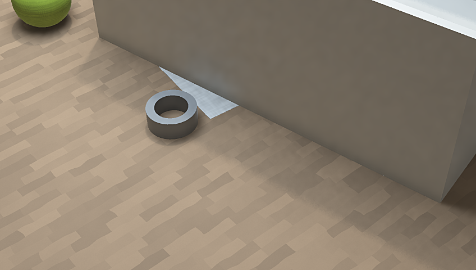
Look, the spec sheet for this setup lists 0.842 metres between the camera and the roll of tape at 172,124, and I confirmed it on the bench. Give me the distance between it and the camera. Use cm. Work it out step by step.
Depth ≈ 84.2 cm (your figure)
No estimate is needed, so the answer is 84.2 cm.
